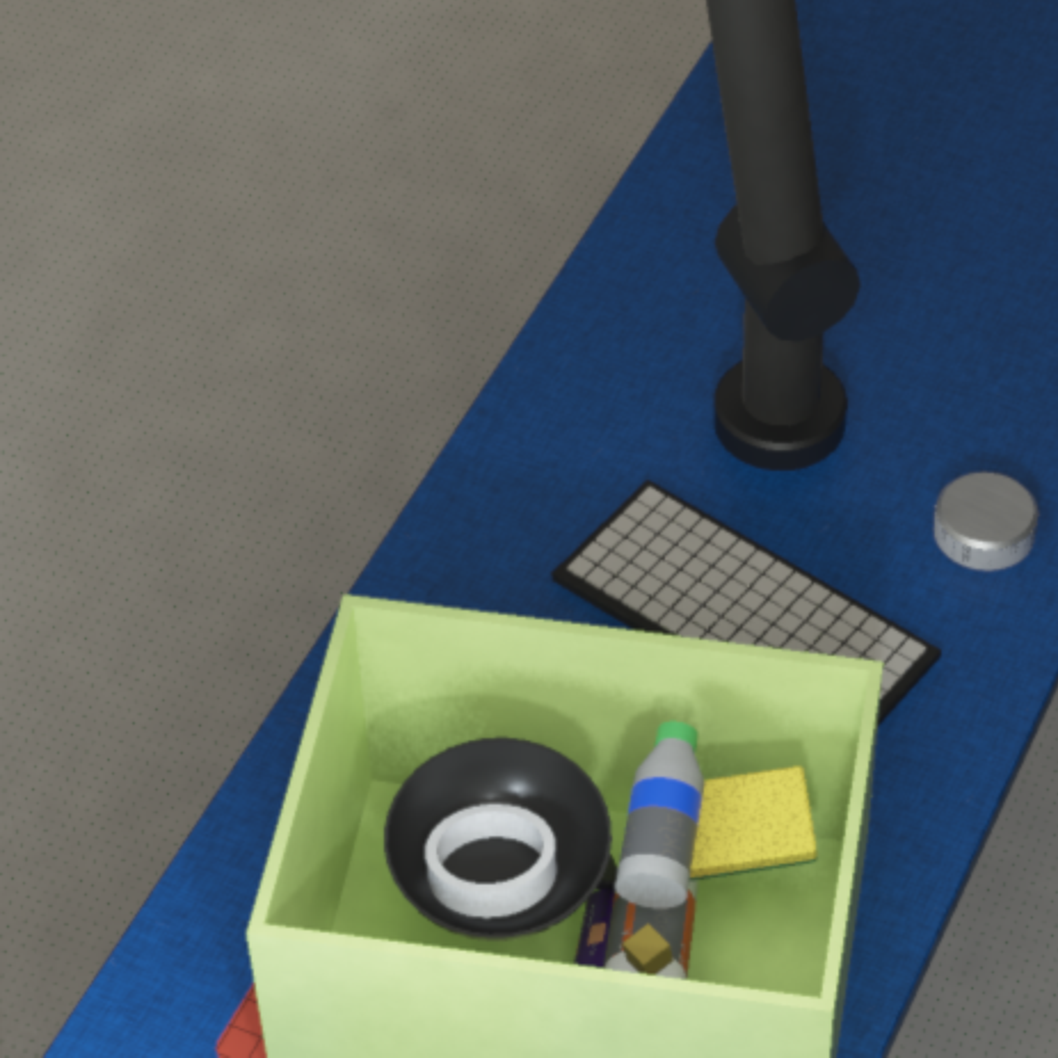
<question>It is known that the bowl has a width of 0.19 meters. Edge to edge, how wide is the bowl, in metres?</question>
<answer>0.19 meters.</answer>
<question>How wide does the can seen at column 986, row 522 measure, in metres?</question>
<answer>0.1 meters.</answer>
